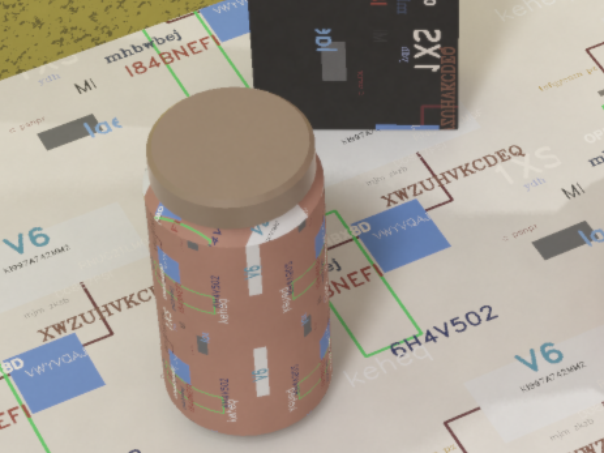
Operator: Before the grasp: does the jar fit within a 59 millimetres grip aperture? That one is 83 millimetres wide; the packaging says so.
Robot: no
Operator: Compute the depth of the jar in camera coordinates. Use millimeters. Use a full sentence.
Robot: Seen from the camera, the jar lies at a depth of 1296 millimetres.
